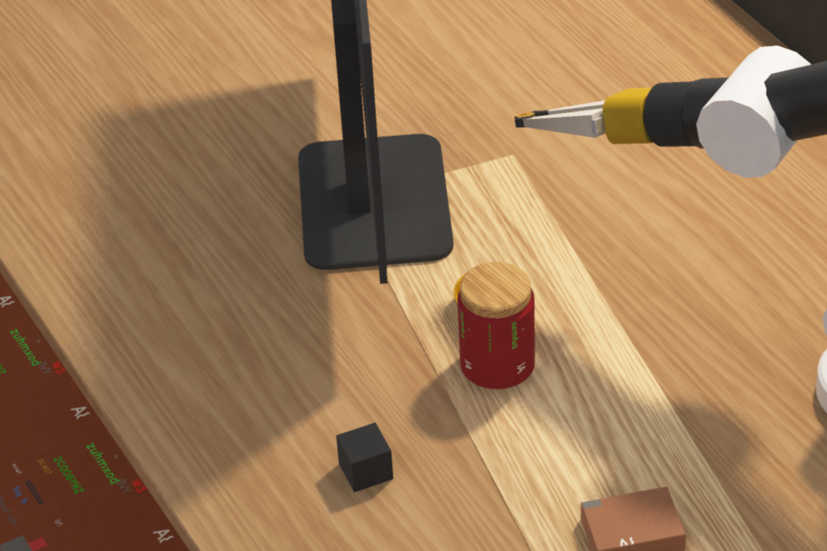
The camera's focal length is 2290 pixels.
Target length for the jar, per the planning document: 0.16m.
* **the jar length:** 0.14m
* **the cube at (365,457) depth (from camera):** 2.31m
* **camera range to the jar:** 2.36m
